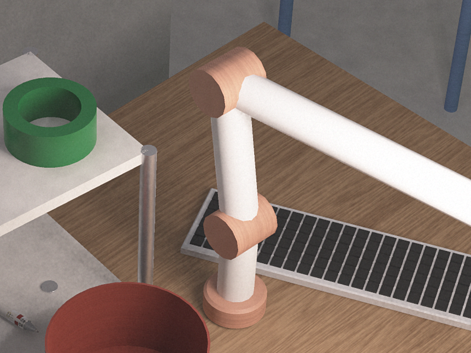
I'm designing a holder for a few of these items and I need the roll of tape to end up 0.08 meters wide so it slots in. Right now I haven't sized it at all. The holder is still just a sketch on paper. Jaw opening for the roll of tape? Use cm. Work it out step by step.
Depth ≈ 206.2 cm
Edge pixels: (3, 122), (96, 122)
Span in pixels = 96 - 3 = 93 px
Focal length ≈ 1730 px
Real span = depth · span in pixels / focal length = 206.2 · 93 / 1730 = 11.1 cm
